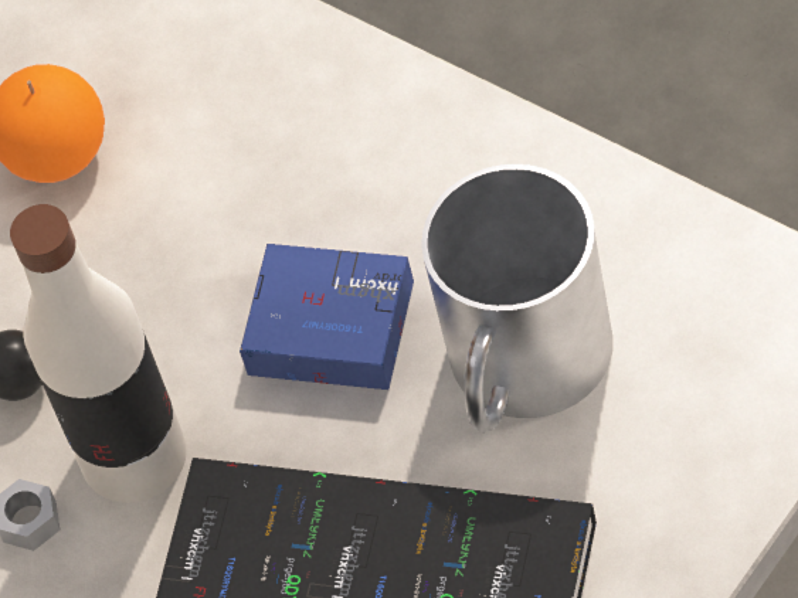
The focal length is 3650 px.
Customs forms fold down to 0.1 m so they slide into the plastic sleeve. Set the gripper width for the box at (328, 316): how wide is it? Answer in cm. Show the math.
Distance from the camera ~ 200.4 cm
Edge pixels: (251, 308), (403, 323)
Size in pixels = sqrt((403 - 251)**2 + (323 - 308)**2) = 153 px
Real size = distance from the camera * size in pixels / focal length = 200.4 * 153 / 3650 = 8.4 cm
